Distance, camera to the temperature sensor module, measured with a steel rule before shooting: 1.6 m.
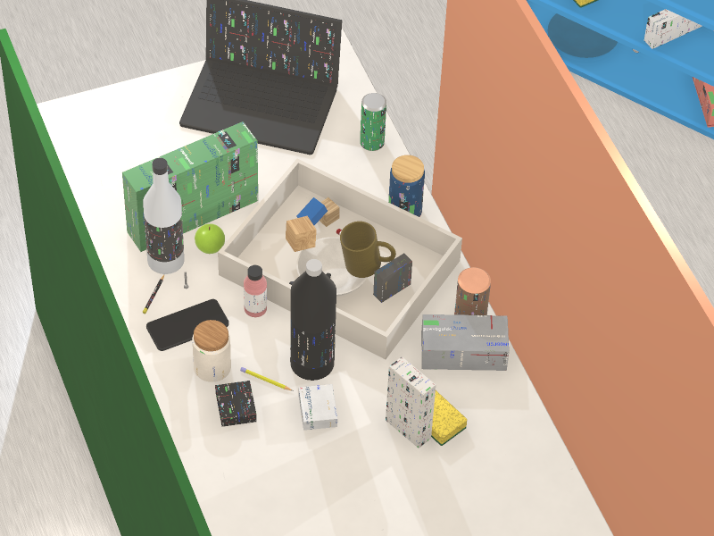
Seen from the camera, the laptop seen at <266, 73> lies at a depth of 4.9 m.
